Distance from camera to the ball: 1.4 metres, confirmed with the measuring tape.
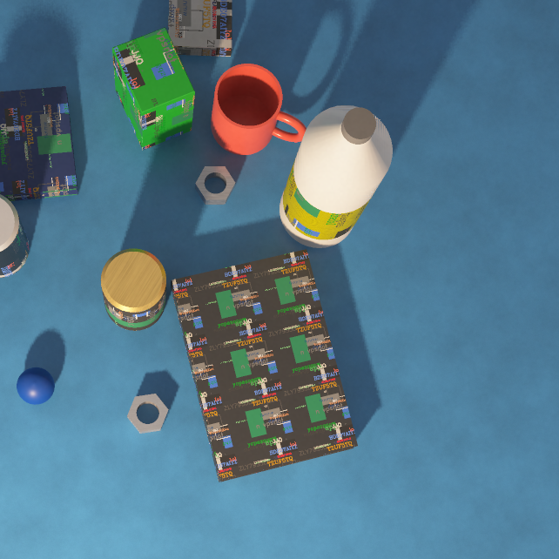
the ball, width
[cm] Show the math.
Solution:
Distance from the camera ≈ 140.0 cm (given)
Edges: (22, 398), (48, 372)
Span in the image = √((48 − 22)² + (398 − 372)²) = 37 px
Focal length ≈ 1340 px
Real span = distance from the camera × span in the image ÷ focal length = 140.0 × 37 ÷ 1340 = 3.9 cm
